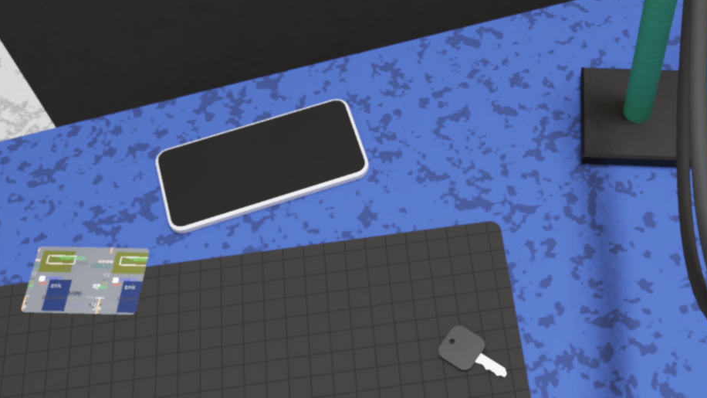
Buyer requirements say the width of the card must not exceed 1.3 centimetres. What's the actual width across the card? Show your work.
Depth ≈ 77.9 cm
Opposite edges: (84, 313), (86, 247)
Size in the image = √((86 − 84)² + (313 − 247)²) = 66 px
Focal length ≈ 1040 px
Actual size = depth × size in the image / focal length = 77.9 × 66 / 1040 = 4.9 cm
